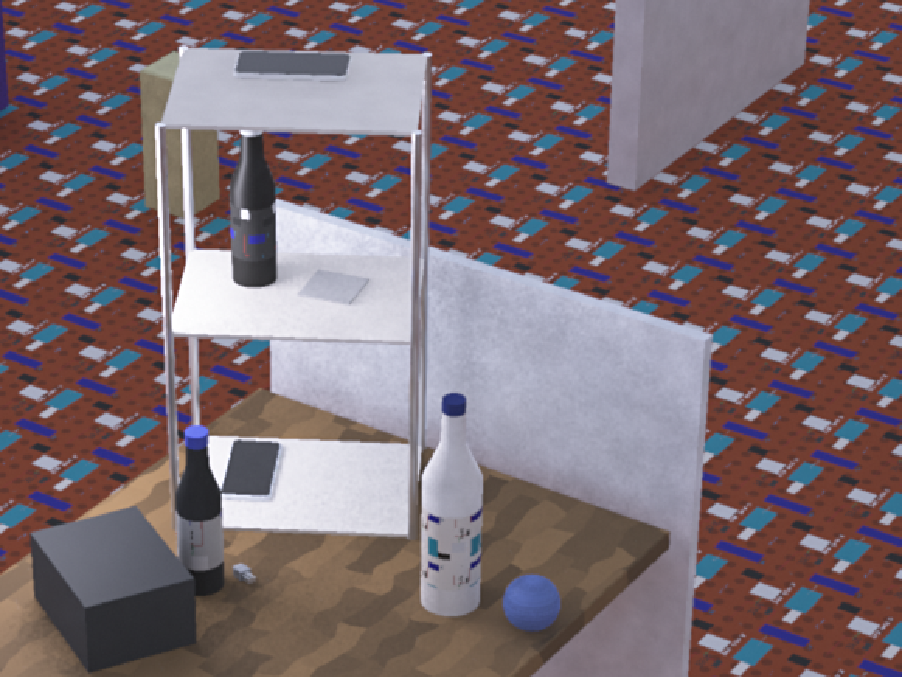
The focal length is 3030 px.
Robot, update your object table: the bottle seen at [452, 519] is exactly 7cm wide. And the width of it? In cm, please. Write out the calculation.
Real span ≈ 7.0 cm (as stated)
There's nothing to calculate: the width is 7.0 cm.
